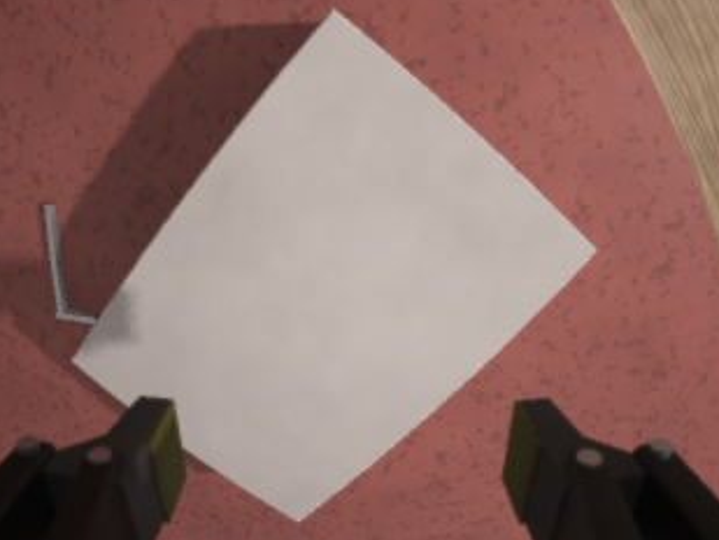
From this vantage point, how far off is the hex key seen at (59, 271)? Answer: 0.242 meters.
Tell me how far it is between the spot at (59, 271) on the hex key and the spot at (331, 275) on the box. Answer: 0.147 meters.
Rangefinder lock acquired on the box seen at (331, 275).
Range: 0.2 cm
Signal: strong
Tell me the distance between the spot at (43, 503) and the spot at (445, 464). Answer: 0.233 meters.
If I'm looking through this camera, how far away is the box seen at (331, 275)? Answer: That 0.2 cm doesn't fit this picture. I'd estimate 0.195 meters.
